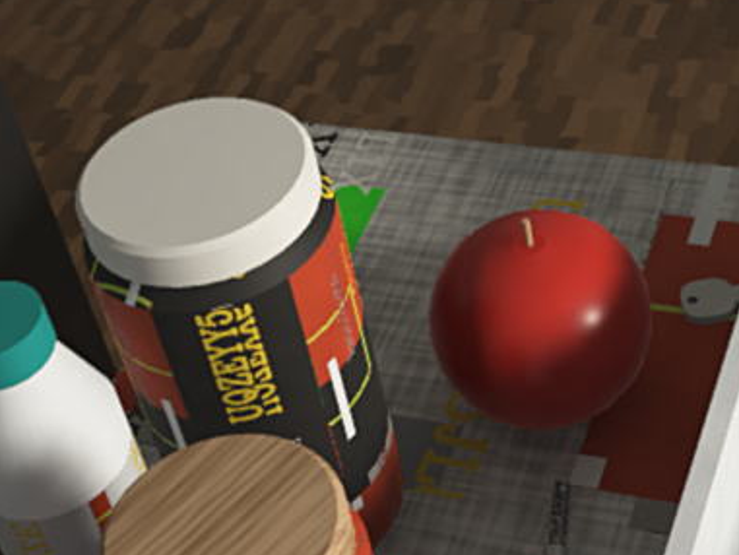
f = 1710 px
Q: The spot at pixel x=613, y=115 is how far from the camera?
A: Roughly 81.3 inches.
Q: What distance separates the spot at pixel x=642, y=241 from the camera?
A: Roughly 25.9 inches.
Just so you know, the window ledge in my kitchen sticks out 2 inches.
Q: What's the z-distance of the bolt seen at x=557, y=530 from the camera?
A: Roughly 21.9 inches.
